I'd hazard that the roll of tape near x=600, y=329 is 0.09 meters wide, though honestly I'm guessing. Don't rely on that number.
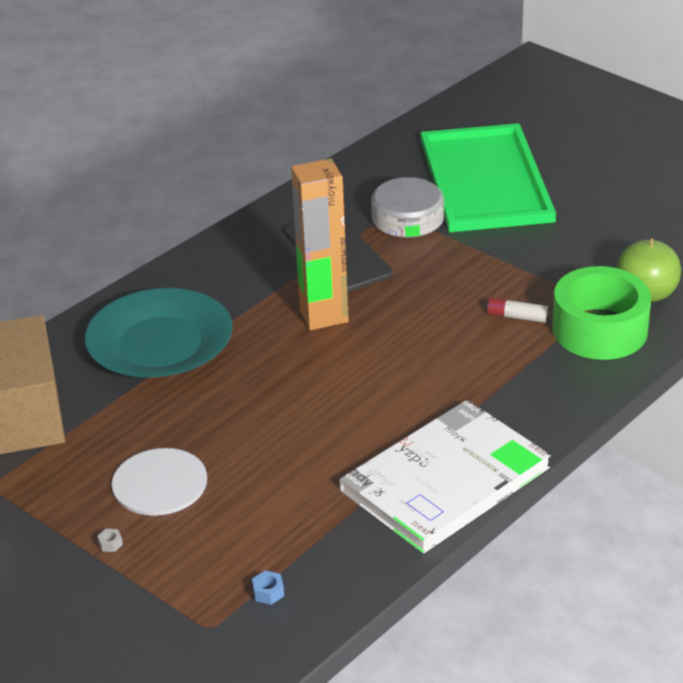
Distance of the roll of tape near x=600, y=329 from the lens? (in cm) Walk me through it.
Physical span ≈ 10.0 cm
Endpoints: (554, 308), (648, 317)
Span in pixels = sqrt((648 - 554)^2 + (317 - 308)^2) = 94 px
Focal length ≈ 1650 px
Distance from the camera = focal length * physical span / span in pixels = 1650 * 10.0 / 94 = 175.5 cm
